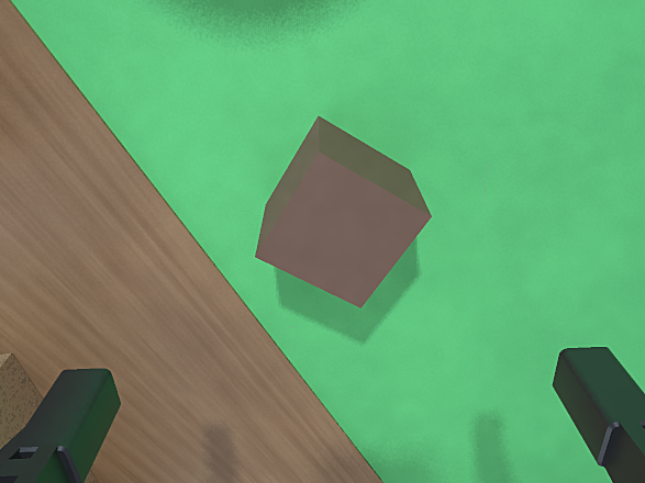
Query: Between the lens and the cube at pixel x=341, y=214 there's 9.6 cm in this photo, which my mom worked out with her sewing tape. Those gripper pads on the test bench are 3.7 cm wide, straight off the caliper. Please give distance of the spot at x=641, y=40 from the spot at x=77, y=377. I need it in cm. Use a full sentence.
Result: Measured in 3D, the distance from the spot at x=641, y=40 to the spot at x=77, y=377 is 12.4 cm.
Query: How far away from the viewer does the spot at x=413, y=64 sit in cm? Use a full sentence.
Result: The spot at x=413, y=64 is at a depth of 10.7 cm.
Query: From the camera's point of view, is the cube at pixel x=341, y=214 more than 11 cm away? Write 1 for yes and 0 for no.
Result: 0
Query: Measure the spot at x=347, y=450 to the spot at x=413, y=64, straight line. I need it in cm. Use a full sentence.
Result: The distance from the spot at x=347, y=450 to the spot at x=413, y=64 is 12.3 cm.
